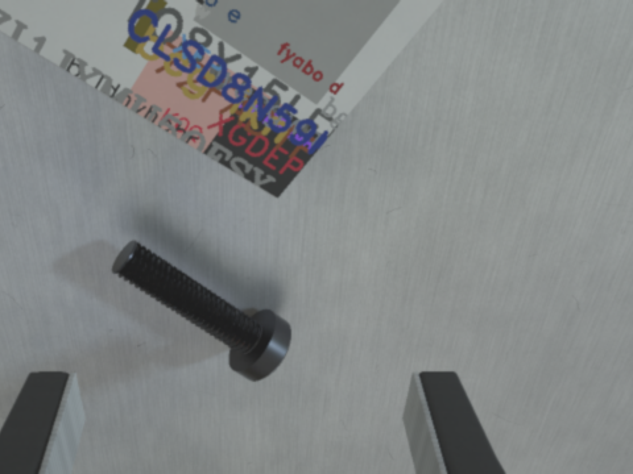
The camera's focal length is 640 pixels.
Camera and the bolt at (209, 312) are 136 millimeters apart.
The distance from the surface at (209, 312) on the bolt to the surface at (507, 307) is 72 millimeters.
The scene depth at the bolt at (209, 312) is 136 millimeters.
